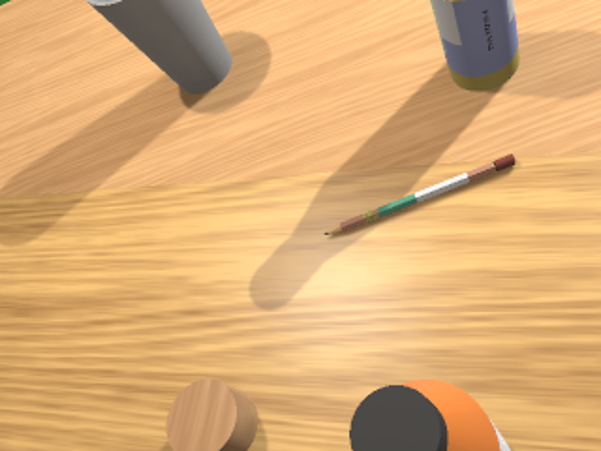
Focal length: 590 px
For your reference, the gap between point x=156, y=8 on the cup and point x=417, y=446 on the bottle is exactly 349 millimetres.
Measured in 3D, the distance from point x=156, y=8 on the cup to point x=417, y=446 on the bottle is 349 millimetres.
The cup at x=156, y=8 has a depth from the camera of 418 millimetres.
